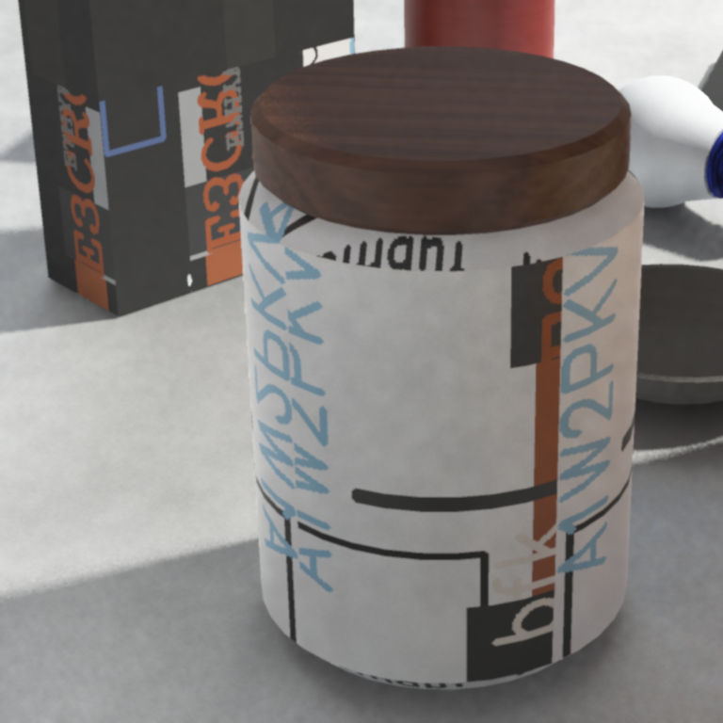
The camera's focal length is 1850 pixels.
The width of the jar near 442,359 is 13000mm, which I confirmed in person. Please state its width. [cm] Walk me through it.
13000mm can't be right, so I'll go by the picture.
Depth ≈ 38.6 cm
Opposite edges: (249, 367), (635, 367)
Size in pixels = 635 - 249 = 386 px
Physical size = depth · size in pixels / focal length = 38.6 · 386 / 1850 = 8.1 cm
